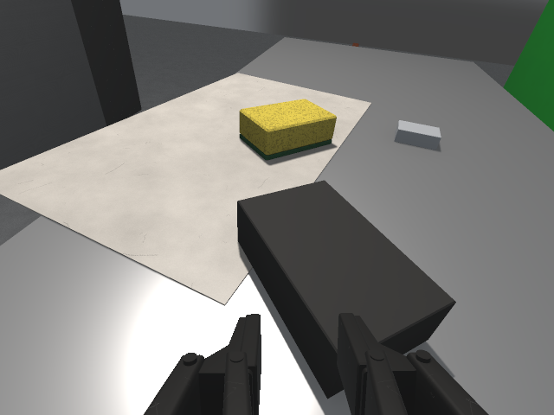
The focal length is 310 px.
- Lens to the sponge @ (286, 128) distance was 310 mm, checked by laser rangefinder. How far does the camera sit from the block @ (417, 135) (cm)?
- 37.2 centimetres
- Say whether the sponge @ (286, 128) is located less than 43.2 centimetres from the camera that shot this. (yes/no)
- Yes
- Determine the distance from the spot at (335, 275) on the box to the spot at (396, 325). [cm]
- 3.6 centimetres
